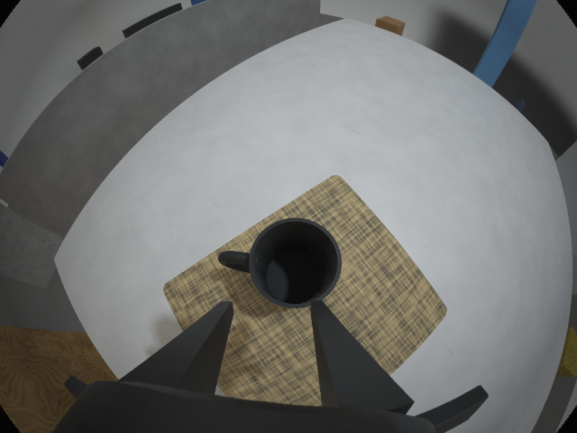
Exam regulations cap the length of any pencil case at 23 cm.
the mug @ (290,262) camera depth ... 24 cm
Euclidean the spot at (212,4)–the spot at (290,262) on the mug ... 66 cm
